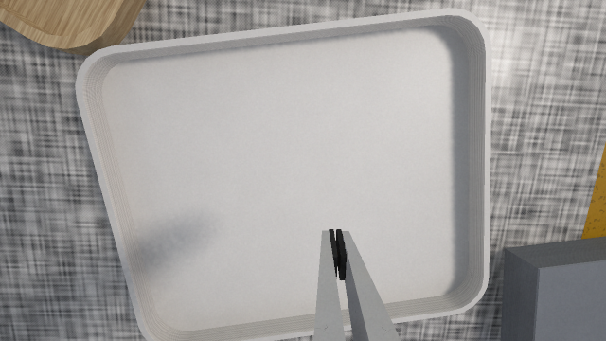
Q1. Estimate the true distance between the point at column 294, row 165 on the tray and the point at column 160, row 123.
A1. About 9.9 centimetres, straight-line.

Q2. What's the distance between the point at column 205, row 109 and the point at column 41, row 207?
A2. approx 14.4 centimetres

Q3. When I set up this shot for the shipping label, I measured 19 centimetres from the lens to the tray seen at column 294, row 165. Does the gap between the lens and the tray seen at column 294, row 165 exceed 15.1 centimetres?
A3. Yep.

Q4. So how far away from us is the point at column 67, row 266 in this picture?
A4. 19.9 centimetres.

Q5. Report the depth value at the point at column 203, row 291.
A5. Depth: 20.5 centimetres.

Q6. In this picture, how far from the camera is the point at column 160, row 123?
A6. The camera is 18 centimetres from the point at column 160, row 123.

